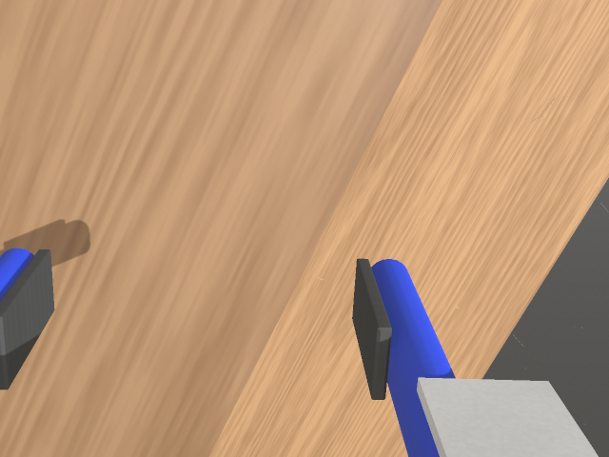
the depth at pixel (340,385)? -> roughly 32.5 centimetres
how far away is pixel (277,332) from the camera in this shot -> roughly 31.6 centimetres
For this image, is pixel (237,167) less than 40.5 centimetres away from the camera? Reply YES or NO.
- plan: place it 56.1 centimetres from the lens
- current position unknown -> YES
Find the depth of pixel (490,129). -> roughly 29.3 centimetres
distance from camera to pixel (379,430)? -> roughly 33.2 centimetres
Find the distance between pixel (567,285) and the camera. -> roughly 97.4 centimetres
